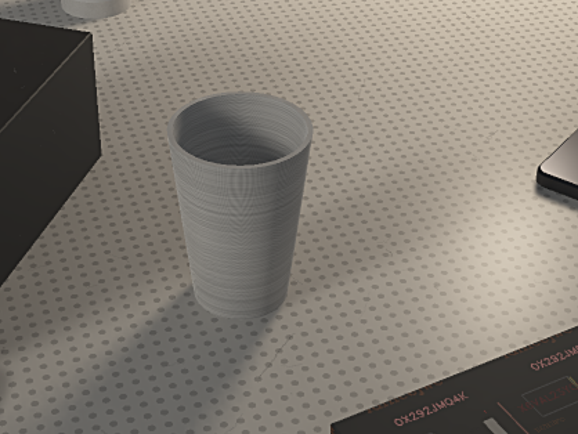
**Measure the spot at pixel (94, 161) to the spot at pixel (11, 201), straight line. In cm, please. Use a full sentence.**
The vector from the spot at pixel (94, 161) to the spot at pixel (11, 201) has a length of 12.3cm.

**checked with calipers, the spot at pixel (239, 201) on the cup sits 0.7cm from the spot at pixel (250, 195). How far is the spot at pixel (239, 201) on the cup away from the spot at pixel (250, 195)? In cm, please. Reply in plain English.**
Straight-line distance, the spot at pixel (239, 201) on the cup to the spot at pixel (250, 195): 0.7cm.

